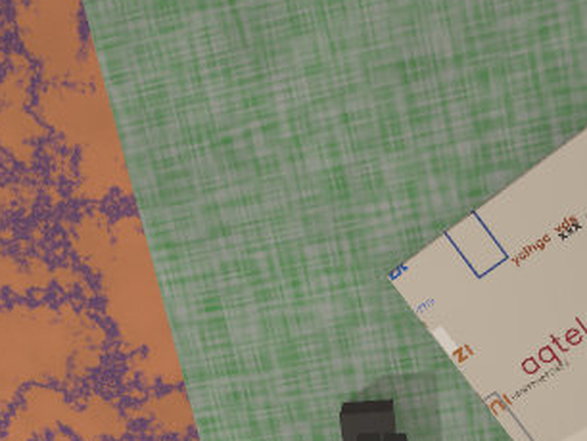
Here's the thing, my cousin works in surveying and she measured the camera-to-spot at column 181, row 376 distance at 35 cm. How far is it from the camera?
35 cm

